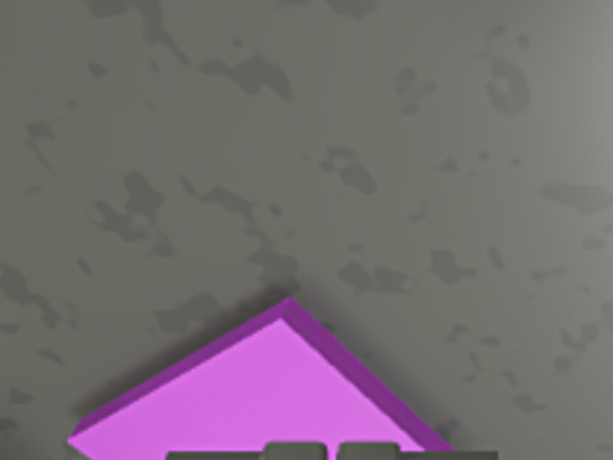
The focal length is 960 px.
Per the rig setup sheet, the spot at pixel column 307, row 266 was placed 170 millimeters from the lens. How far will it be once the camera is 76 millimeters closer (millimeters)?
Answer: 94 millimeters
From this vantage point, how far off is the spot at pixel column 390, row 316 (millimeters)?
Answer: 171 millimeters
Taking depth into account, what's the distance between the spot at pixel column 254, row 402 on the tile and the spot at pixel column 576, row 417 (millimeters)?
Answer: 62 millimeters
